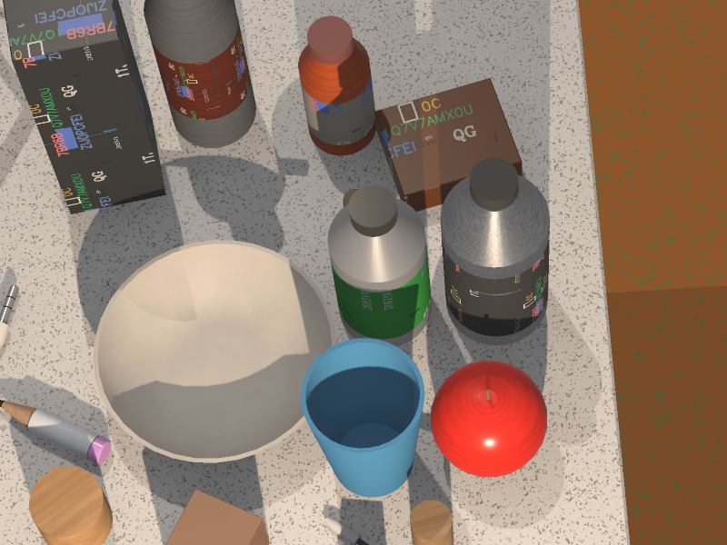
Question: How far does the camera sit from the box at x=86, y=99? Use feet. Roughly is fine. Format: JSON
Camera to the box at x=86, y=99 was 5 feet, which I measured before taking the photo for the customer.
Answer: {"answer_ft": 5}

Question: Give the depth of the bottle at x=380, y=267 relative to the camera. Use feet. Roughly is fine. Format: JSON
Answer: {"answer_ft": 5}

